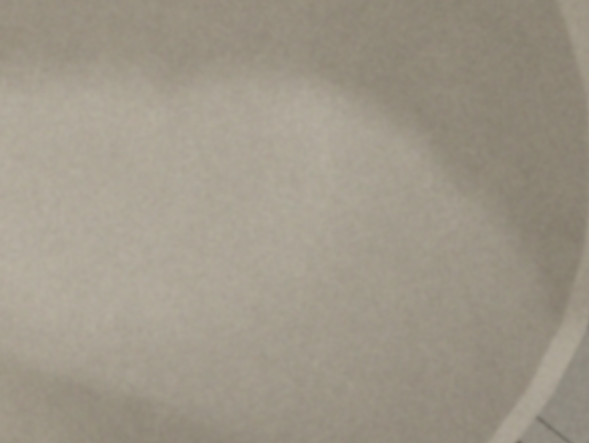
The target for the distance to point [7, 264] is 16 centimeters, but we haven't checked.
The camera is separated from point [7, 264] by 13.2 centimeters.
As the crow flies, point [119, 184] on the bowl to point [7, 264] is 2 centimeters.
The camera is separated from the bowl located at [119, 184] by 13.1 centimeters.
